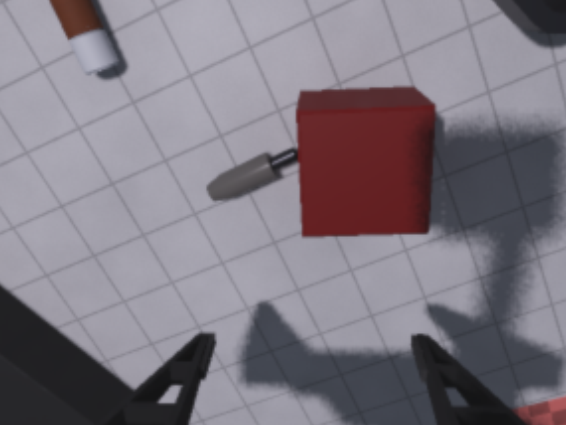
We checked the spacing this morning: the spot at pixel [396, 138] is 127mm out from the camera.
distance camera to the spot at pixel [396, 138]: 127mm
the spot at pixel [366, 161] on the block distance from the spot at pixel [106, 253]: 101mm
